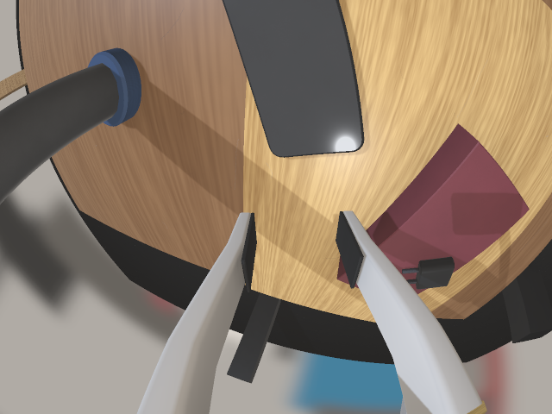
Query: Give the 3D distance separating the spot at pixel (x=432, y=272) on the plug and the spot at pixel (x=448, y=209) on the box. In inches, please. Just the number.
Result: 2.4
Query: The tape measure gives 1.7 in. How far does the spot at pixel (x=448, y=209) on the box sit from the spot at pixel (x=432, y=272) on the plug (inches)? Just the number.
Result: 1.7
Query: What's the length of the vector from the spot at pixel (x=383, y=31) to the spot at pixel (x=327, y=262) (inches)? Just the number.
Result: 6.7
